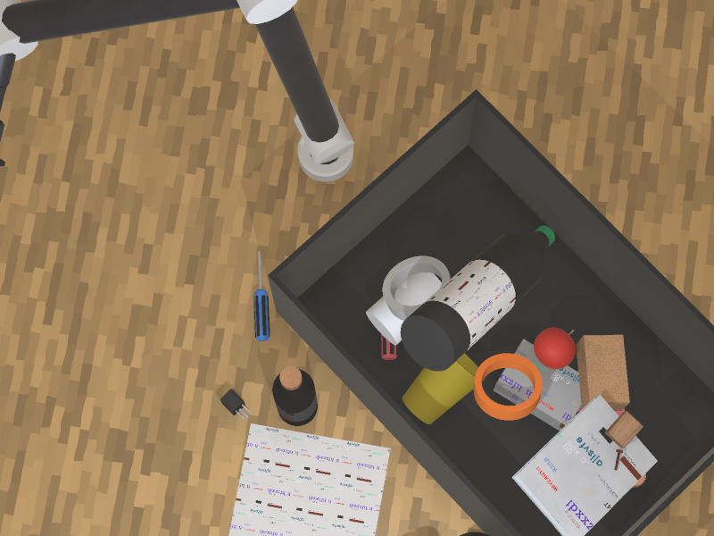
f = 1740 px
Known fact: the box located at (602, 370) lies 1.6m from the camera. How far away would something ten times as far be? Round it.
16m
